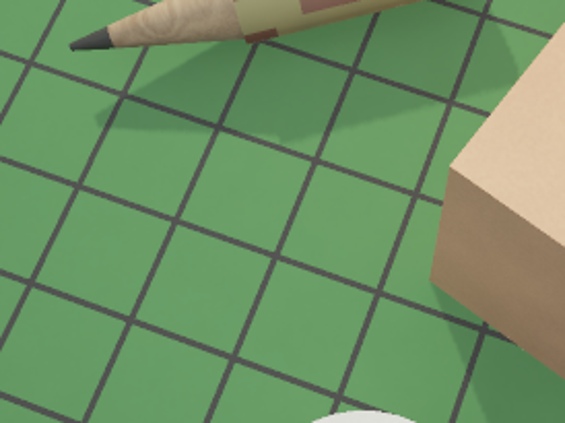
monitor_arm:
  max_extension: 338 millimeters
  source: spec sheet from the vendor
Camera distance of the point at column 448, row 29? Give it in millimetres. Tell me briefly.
195 millimeters.
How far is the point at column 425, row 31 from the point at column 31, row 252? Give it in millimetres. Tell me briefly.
111 millimeters
